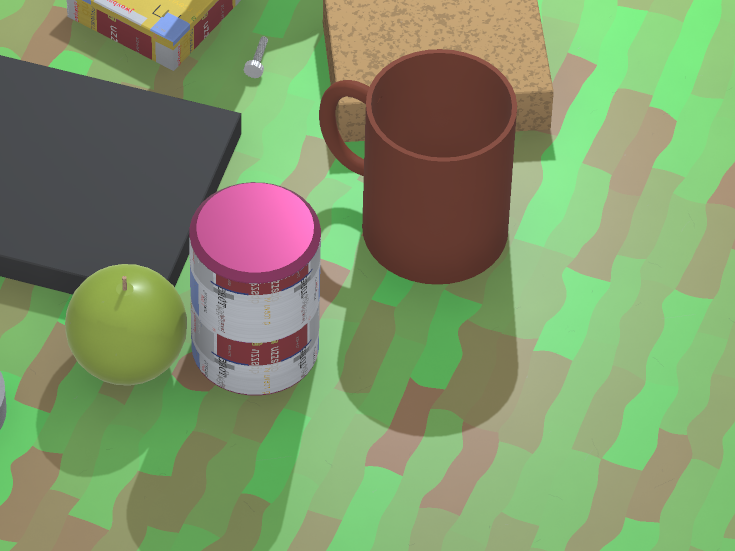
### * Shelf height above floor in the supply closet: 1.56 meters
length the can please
close to 0.13 meters

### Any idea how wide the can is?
Around 0.07 meters, I'd say.

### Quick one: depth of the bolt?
Approximately 2.49 meters.

